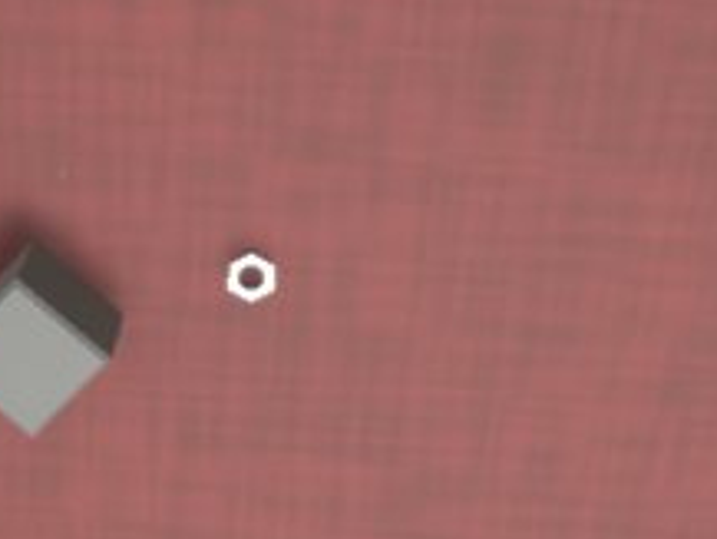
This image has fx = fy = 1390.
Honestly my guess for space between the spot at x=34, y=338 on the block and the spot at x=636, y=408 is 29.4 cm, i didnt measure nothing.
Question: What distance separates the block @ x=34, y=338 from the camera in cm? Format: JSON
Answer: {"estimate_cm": 29.9}

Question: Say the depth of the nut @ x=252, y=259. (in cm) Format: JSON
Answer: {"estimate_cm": 31.9}

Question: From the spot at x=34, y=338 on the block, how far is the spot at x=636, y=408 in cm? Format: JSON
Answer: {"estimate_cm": 14.5}

